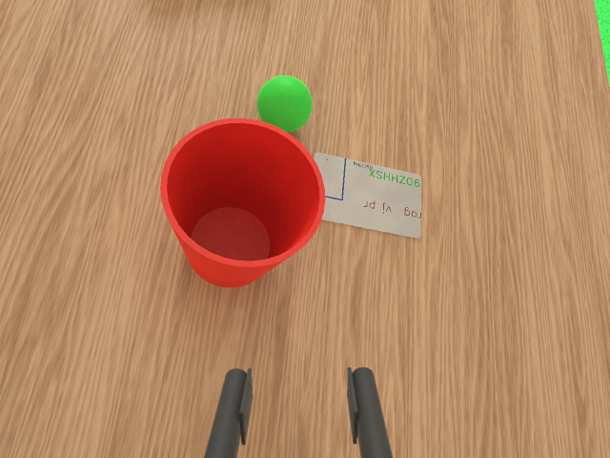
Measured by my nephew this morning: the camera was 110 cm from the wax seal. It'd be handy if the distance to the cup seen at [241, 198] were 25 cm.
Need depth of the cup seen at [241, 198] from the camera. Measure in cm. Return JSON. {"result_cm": 31.3}
